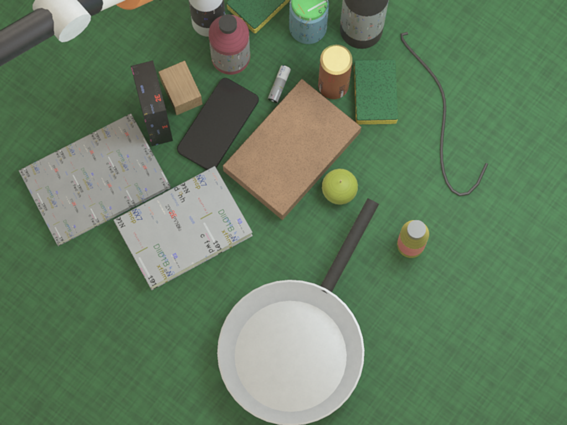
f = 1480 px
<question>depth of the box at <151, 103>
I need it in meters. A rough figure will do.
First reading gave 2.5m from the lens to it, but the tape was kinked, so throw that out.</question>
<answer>2.4</answer>
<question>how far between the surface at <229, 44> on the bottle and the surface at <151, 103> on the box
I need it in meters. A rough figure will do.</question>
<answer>0.2</answer>
